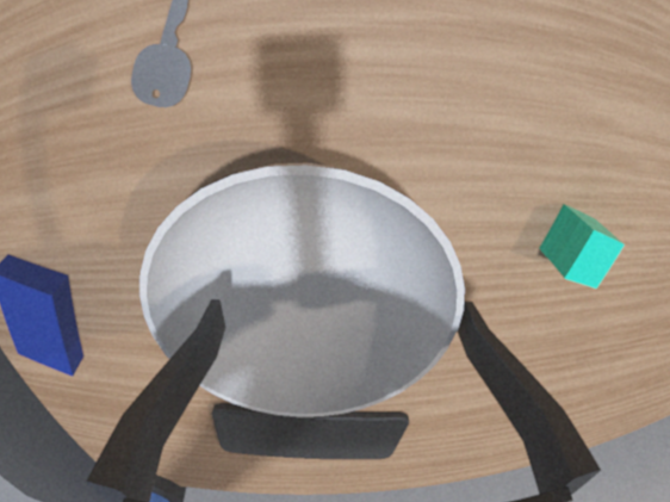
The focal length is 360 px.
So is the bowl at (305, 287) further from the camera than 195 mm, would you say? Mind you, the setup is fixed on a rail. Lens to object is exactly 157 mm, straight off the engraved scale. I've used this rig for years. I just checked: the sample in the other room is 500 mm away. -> no
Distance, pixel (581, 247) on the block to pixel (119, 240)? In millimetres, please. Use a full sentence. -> A straight line from pixel (581, 247) on the block to pixel (119, 240) would be 200 mm long.
